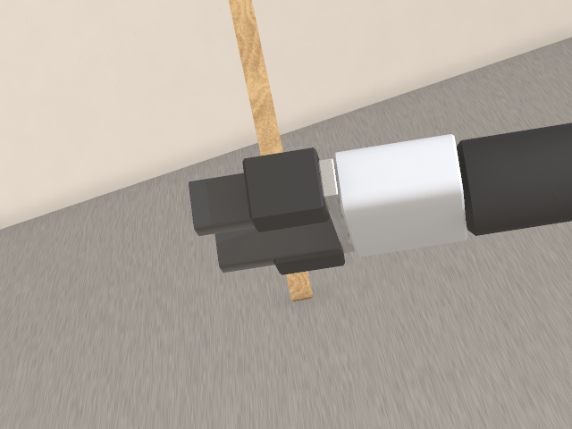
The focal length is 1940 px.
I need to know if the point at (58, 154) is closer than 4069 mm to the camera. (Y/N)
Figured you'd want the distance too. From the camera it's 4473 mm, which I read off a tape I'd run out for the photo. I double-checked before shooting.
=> N
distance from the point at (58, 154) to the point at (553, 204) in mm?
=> 3613 mm
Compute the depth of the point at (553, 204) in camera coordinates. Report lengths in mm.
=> 922 mm
